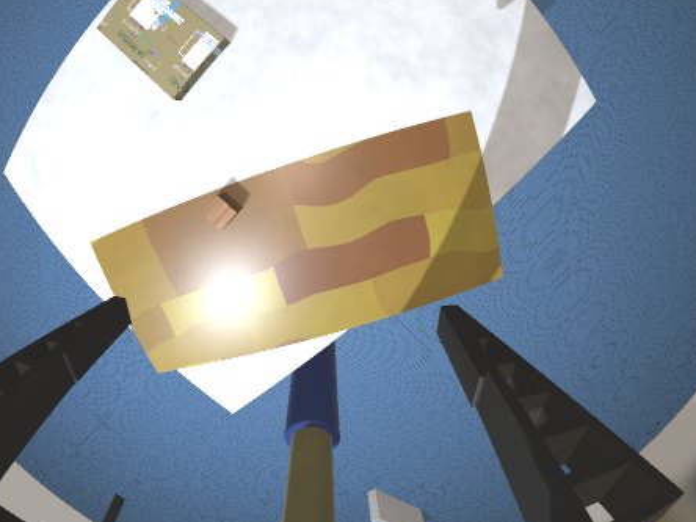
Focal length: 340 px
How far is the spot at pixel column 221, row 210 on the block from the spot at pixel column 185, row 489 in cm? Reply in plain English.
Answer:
That's roughly 267 cm.
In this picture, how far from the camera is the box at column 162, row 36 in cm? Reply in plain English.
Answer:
Its depth is about 29 cm.
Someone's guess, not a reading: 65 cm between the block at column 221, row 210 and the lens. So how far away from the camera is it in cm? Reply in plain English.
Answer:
About 36 cm.
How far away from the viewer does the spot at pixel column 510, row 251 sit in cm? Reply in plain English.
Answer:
Somewhere near 147 cm.
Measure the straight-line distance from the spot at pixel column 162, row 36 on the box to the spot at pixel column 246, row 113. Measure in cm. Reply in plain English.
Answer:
Just about 14 cm.
